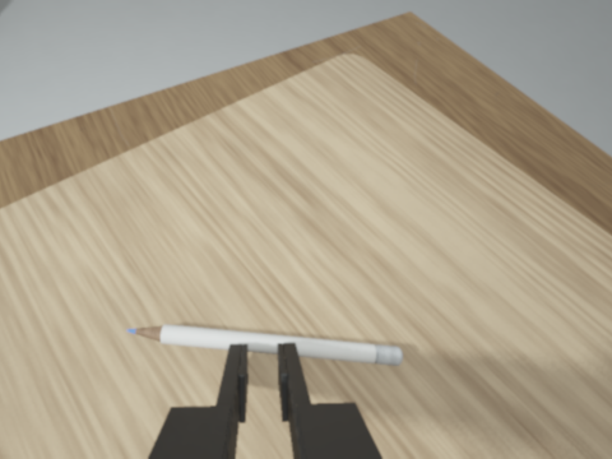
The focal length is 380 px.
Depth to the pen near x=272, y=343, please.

around 5.8 inches

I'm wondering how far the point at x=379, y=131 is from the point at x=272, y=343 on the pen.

around 5.6 inches

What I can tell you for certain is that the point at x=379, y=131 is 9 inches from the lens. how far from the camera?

9 inches

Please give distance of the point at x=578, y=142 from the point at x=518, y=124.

around 1.4 inches

